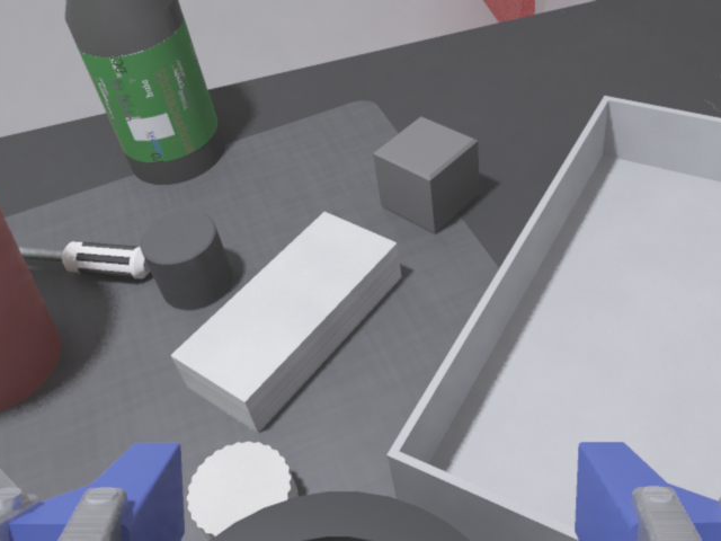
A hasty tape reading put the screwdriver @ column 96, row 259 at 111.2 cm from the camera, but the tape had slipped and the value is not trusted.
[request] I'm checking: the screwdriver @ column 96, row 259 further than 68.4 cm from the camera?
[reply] No.
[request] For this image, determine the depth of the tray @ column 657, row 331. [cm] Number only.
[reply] 29.4
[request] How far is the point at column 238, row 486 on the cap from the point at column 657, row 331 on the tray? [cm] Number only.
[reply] 16.5
